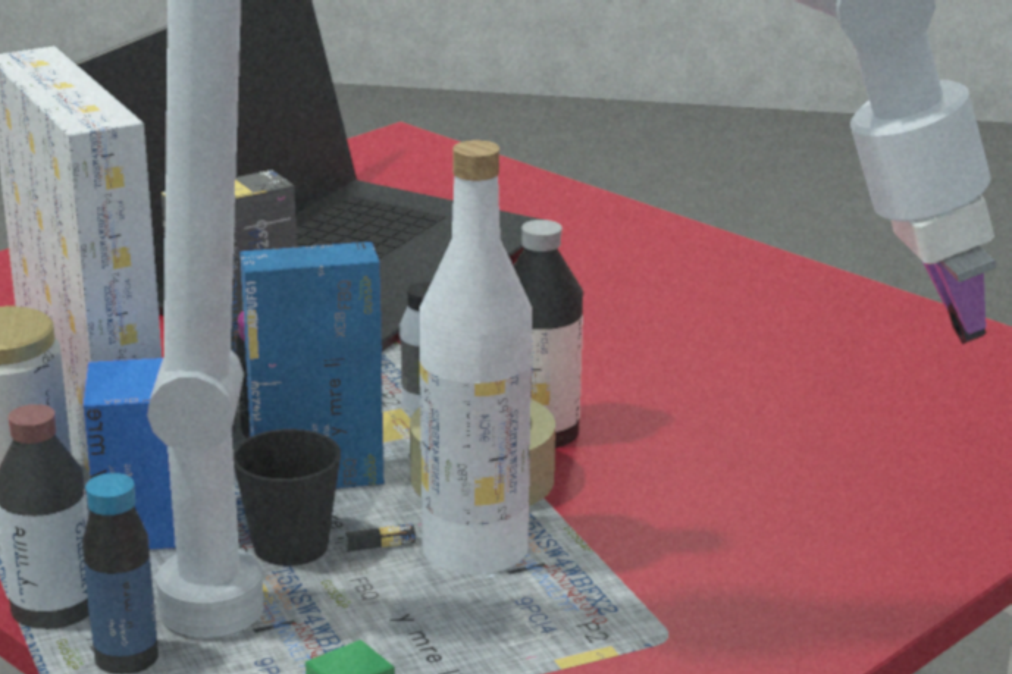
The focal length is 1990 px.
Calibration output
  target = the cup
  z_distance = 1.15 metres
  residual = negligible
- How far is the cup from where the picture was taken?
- 1.15 metres
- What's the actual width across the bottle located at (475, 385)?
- 0.06 metres
